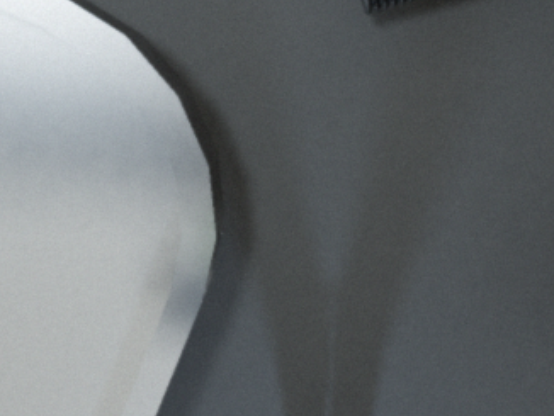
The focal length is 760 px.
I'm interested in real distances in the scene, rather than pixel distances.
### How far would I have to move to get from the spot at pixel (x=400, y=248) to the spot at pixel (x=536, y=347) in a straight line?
Going straight from the spot at pixel (x=400, y=248) to the spot at pixel (x=536, y=347) covers 1.5 inches.

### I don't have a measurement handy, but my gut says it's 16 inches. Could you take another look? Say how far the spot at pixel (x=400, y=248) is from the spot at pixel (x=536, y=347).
Taking depth into account, the spot at pixel (x=400, y=248) and the spot at pixel (x=536, y=347) are 1.5 inches apart.

